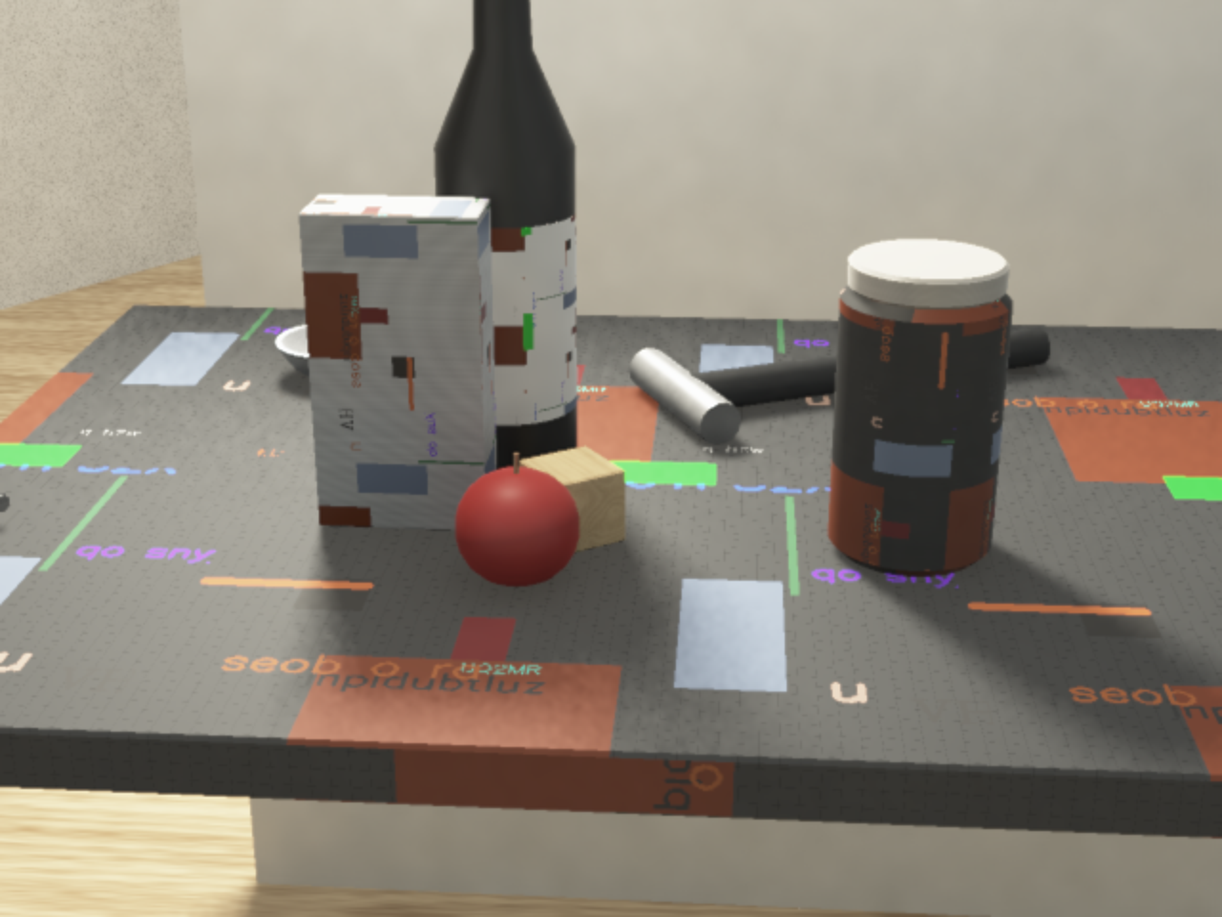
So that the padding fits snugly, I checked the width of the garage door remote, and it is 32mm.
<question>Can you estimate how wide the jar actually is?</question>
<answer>82mm</answer>
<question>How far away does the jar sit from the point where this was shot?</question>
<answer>832mm</answer>
